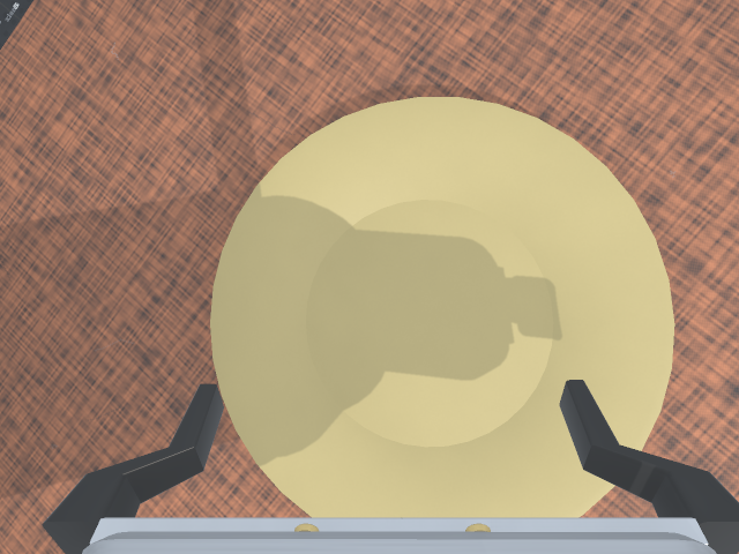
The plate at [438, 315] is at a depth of 194 millimeters.
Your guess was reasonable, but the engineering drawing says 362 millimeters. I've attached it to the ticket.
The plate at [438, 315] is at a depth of 362 millimeters.
